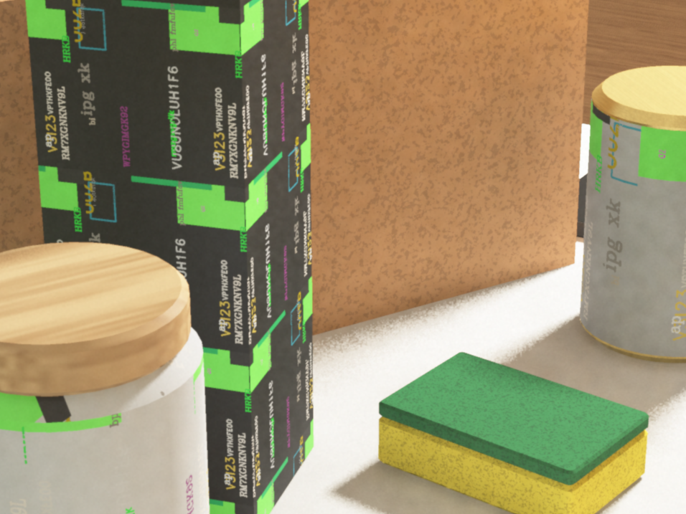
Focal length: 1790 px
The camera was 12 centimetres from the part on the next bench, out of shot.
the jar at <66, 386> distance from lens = 45.8 centimetres
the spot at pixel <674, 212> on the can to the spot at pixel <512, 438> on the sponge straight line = 13.7 centimetres
